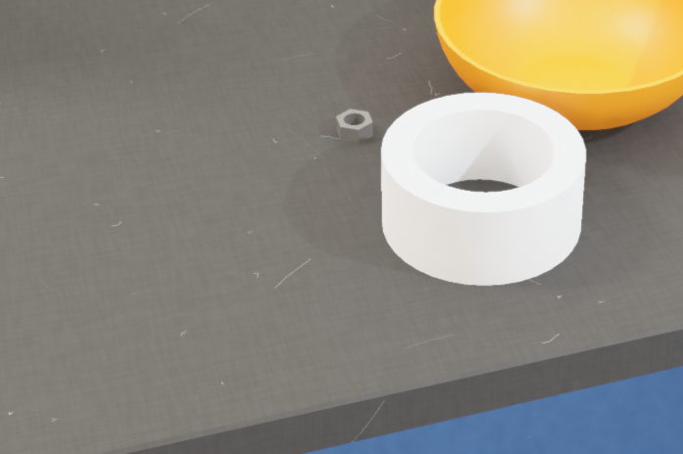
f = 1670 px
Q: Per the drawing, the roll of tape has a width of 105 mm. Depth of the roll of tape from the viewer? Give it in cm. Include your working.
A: True size = 10.5 cm (your figure)
Endpoints: (382, 189), (582, 189)
Size in the image = 582 − 382 = 200 px
Depth = focal length × true size ÷ size in the image = 1670 × 10.5 ÷ 200 = 87.7 cm
